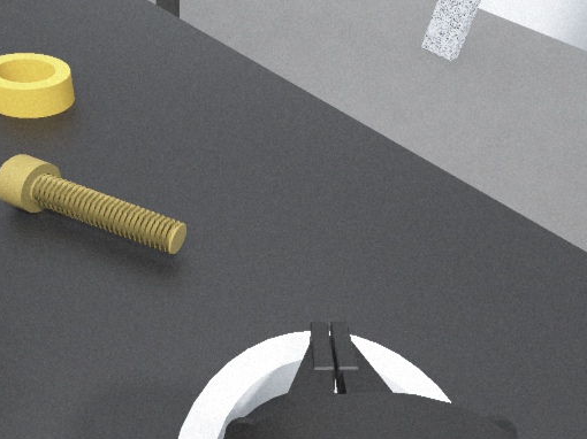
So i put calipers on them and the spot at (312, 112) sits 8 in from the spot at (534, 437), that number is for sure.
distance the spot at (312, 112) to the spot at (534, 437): 8 in
